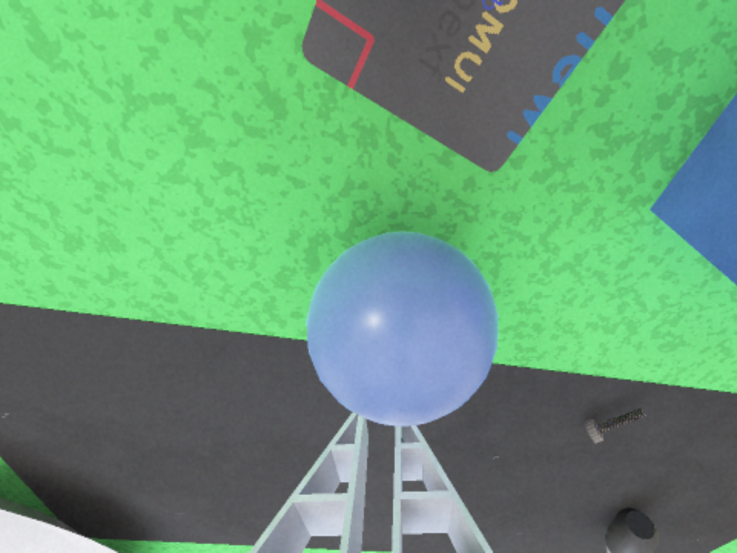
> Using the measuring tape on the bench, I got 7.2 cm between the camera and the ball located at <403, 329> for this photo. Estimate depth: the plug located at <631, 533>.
19.4 cm from the camera.
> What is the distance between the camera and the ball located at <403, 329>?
That's 7.2 cm.
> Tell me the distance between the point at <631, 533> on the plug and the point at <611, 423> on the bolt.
10.7 cm
